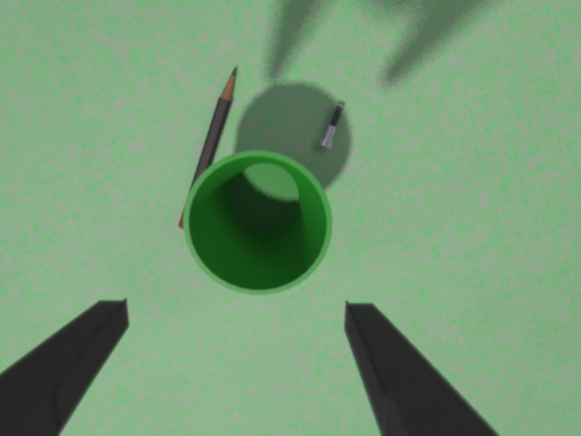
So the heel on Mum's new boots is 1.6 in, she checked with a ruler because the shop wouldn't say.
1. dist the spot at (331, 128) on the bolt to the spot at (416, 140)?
2.4 in
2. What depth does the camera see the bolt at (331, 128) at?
10.8 in
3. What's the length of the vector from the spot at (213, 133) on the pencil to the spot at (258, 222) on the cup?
2.9 in
